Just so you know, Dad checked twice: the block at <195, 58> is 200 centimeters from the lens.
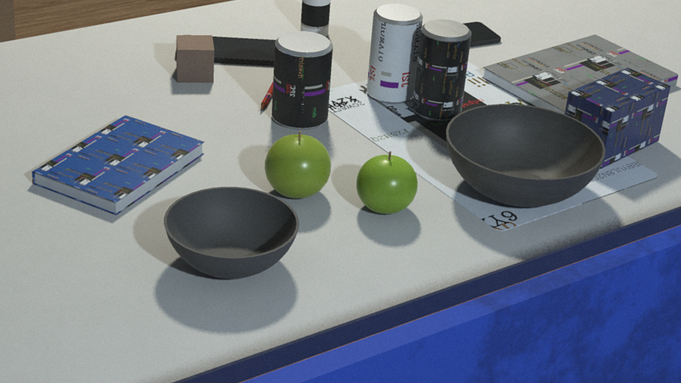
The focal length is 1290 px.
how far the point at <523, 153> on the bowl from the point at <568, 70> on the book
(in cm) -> 31 cm
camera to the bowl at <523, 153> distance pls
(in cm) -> 186 cm
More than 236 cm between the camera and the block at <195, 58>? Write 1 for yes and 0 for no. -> 0
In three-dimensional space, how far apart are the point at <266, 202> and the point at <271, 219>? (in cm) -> 2 cm
